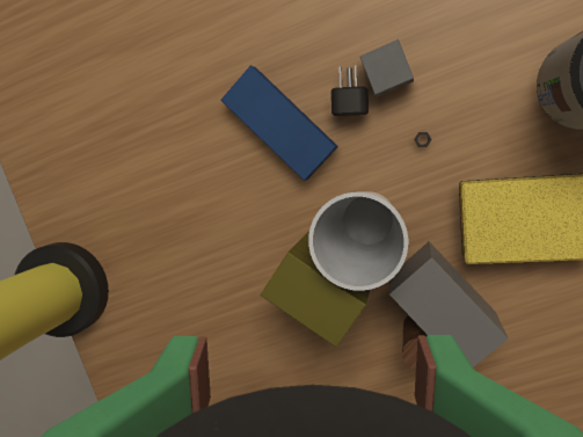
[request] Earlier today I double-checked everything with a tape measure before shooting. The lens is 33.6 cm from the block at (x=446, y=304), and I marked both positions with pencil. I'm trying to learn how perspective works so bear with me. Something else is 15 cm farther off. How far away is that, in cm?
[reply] 48.6 cm
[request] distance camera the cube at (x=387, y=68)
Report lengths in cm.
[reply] 34.7 cm
